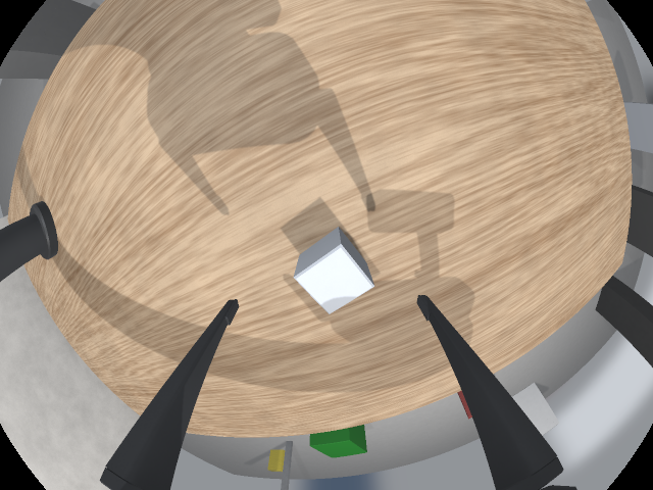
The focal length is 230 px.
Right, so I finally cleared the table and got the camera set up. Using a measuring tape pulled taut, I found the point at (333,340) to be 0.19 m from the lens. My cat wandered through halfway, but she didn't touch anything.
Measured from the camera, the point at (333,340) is 0.19 m away.
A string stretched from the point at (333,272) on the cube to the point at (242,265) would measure 0.08 m.
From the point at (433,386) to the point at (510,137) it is 0.27 m.
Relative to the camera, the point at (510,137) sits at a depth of 0.12 m.
